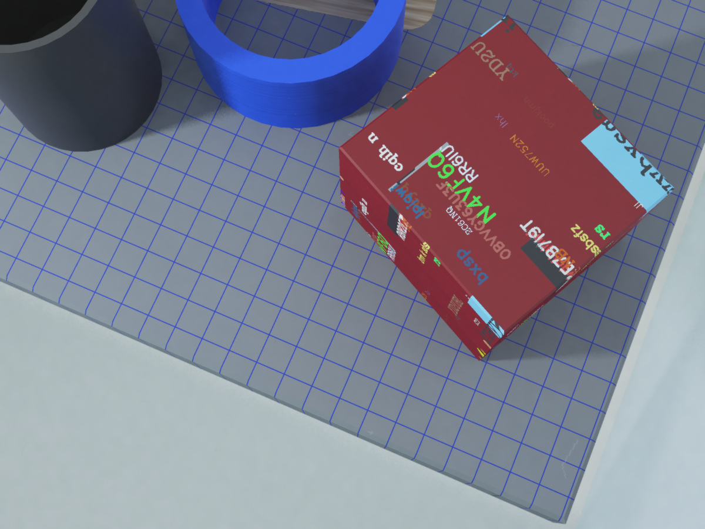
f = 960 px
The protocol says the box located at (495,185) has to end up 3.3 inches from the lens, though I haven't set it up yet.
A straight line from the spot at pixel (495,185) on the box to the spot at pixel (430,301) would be 2.8 inches long.
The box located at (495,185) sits 13.7 inches from the camera.
